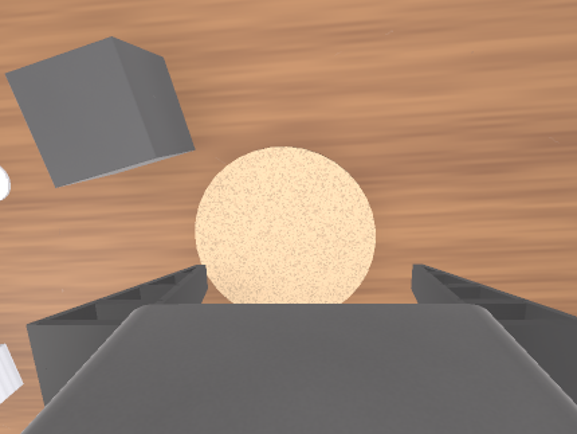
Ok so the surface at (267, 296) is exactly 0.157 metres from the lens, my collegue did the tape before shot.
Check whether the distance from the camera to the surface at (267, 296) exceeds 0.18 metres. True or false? false
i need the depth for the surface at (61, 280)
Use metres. That's 0.168 metres.
